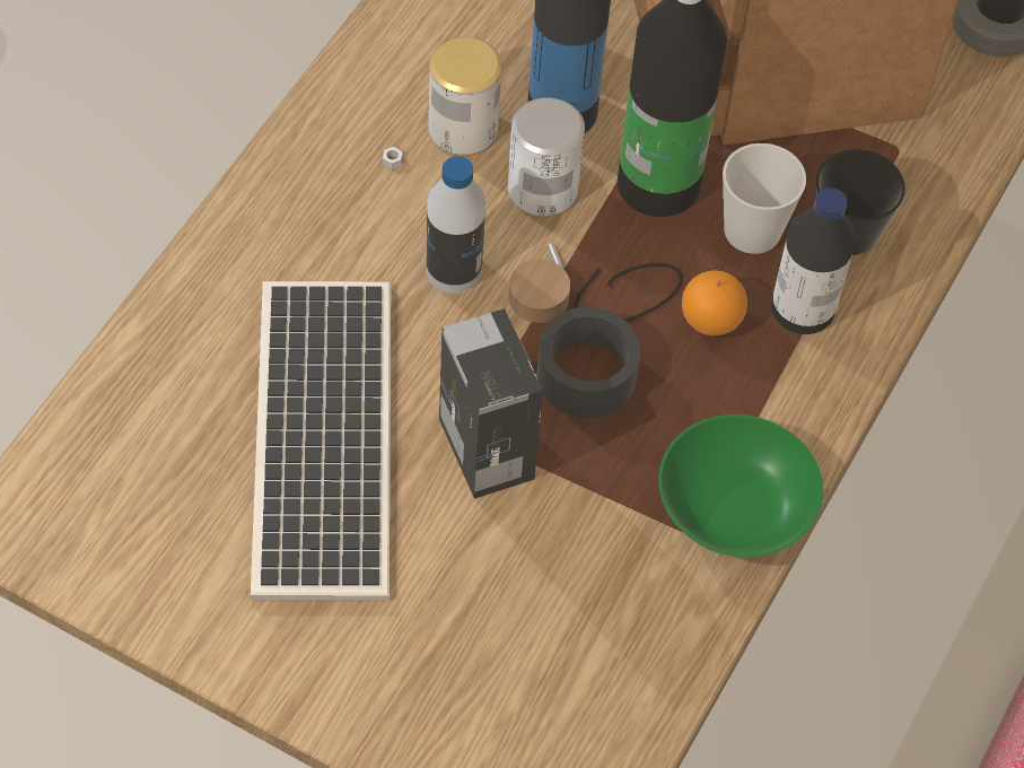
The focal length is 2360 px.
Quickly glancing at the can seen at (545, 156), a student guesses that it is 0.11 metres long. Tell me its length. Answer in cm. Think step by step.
Distance from the camera ~ 241.3 cm
Edges: (541, 215), (550, 98)
Size in the image = sqrt((550 - 541)**2 + (215 - 98)**2) = 117 px
Real size = distance from the camera * size in the image / focal length = 241.3 * 117 / 2360 = 12.0 cm
